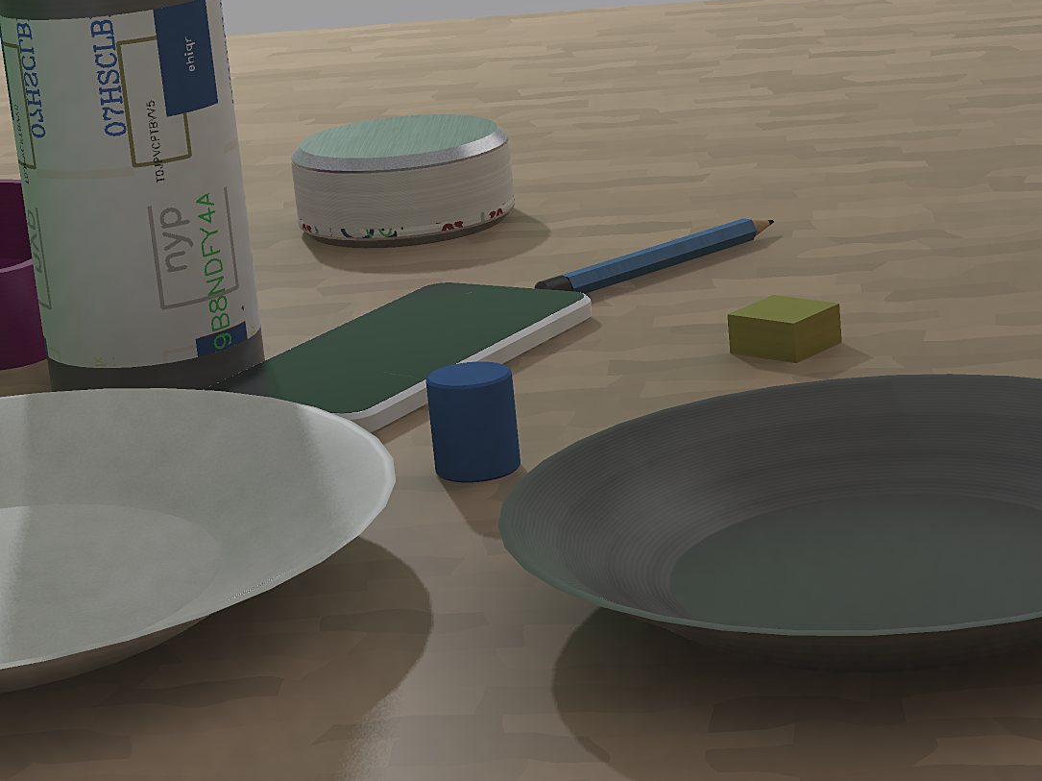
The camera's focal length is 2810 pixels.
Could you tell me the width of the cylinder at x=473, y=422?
Approximately 24mm.
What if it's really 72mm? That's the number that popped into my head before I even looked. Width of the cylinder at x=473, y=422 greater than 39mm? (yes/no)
no
